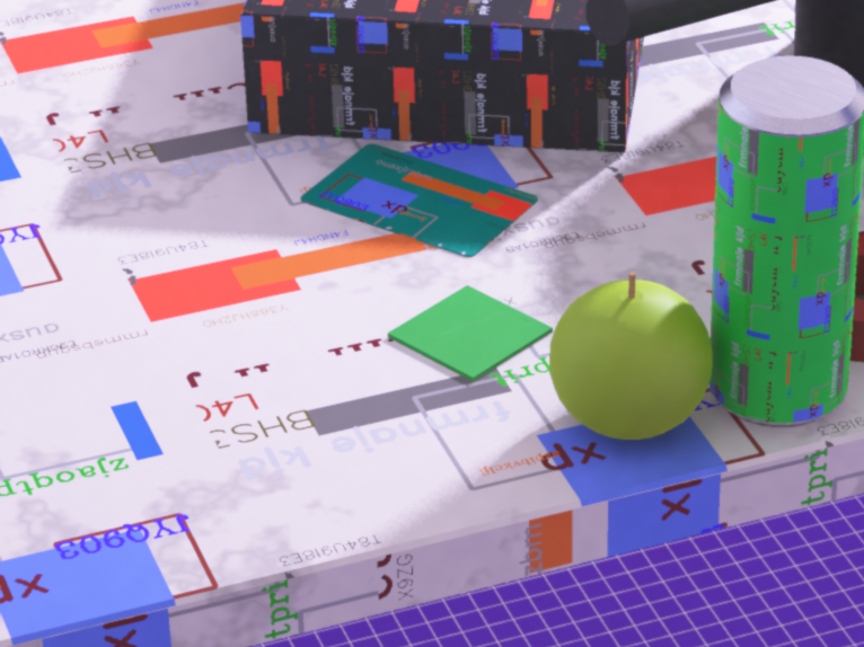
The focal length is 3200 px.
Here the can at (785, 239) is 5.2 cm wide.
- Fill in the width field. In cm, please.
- 5.2 cm.
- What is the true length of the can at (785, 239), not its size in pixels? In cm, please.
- 14 cm.
